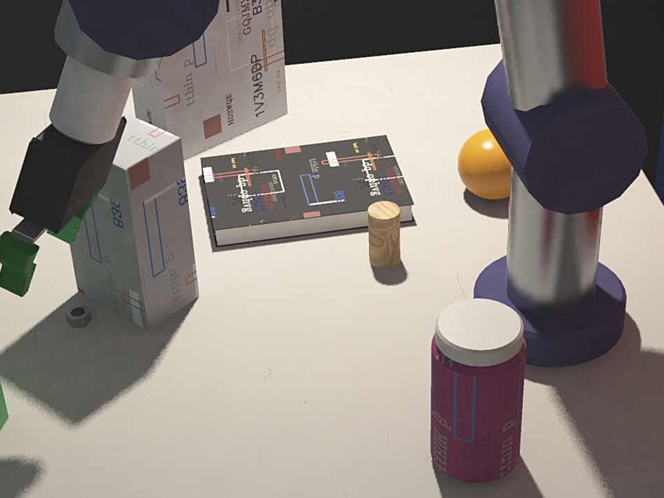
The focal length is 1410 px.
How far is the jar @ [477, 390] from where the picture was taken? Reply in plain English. In camera coordinates, the jar @ [477, 390] has a depth of 0.993 meters.
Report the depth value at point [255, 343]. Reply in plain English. The camera sees point [255, 343] at a depth of 1.198 meters.
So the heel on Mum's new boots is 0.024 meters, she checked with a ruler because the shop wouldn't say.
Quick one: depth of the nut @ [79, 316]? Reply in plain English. The camera is separated from the nut @ [79, 316] by 1.22 meters.
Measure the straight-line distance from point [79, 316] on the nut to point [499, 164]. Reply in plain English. Taking depth into account, point [79, 316] on the nut and point [499, 164] are 0.414 meters apart.
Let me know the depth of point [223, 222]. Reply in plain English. In camera coordinates, point [223, 222] has a depth of 1.312 meters.
